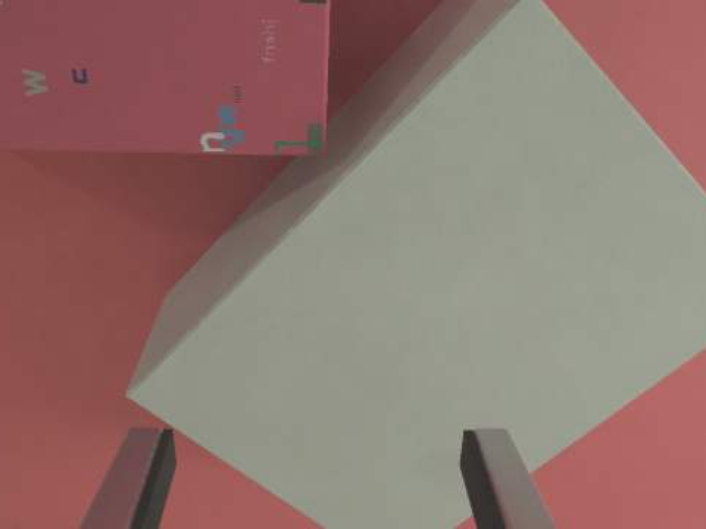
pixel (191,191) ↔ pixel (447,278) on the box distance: 8.9 cm
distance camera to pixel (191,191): 19.9 cm
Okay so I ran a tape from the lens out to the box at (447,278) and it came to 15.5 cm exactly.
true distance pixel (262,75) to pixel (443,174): 4.4 cm
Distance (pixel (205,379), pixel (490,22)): 10.6 cm
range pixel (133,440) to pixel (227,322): 4.2 cm
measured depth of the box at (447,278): 15.5 cm
